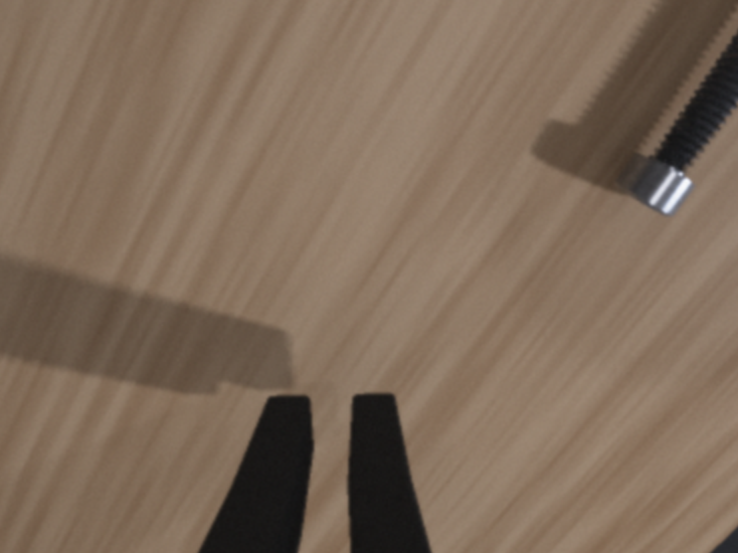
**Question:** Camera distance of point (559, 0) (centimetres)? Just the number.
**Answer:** 10

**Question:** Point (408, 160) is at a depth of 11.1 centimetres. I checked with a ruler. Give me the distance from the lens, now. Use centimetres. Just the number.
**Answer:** 11.1

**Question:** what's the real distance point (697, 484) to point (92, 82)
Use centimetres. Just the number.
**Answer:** 16.3

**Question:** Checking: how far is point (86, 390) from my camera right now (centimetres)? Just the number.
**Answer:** 13.1

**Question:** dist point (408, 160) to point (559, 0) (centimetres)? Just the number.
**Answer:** 3.9

